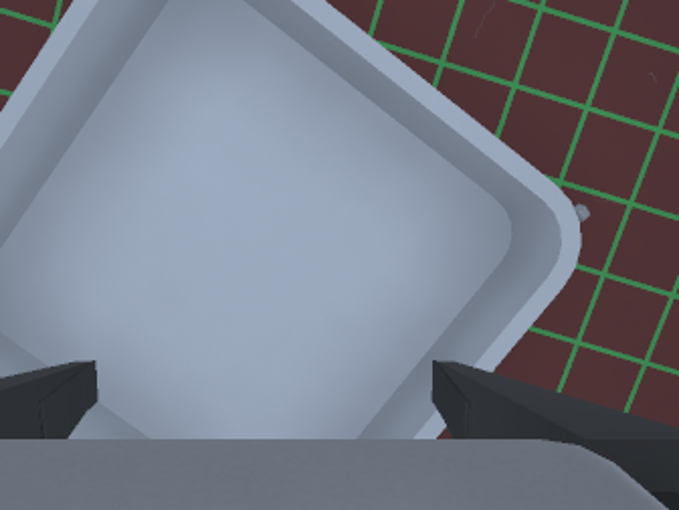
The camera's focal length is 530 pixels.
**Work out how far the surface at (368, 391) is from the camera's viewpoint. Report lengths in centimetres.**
Approx. 21.5 cm.

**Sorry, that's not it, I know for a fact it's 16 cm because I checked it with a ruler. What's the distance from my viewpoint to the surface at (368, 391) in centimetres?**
16 cm.

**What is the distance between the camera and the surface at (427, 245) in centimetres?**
Approx. 15.6 cm.

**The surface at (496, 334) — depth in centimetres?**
Approx. 13 cm.

